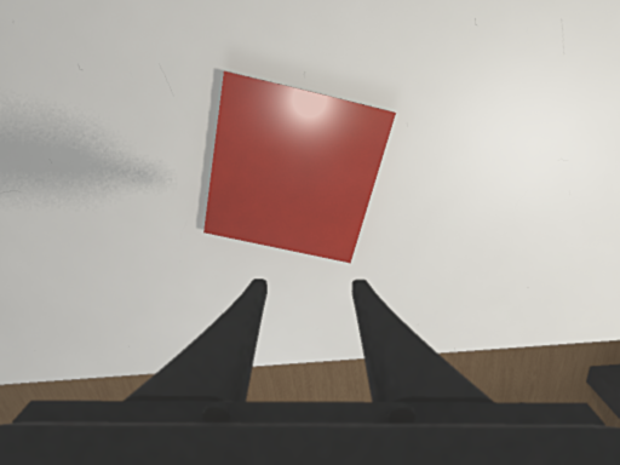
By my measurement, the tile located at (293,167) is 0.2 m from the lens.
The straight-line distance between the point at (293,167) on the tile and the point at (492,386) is 1.39 m.
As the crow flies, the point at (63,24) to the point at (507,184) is 0.25 m.
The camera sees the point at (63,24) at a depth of 0.18 m.
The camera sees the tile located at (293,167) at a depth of 0.2 m.
